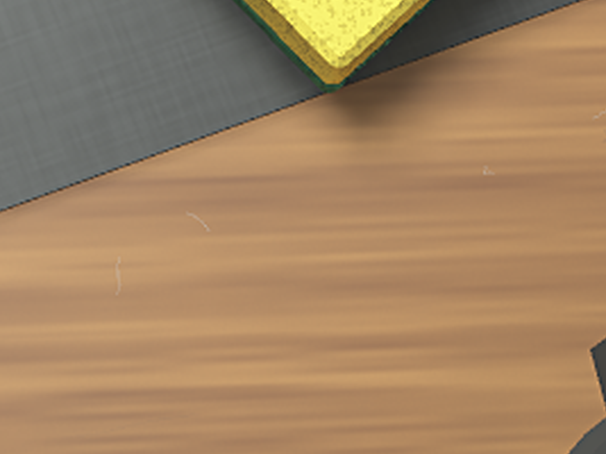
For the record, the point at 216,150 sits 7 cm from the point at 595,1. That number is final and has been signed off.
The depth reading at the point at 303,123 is 90 cm.
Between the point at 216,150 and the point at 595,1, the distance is 7 cm.
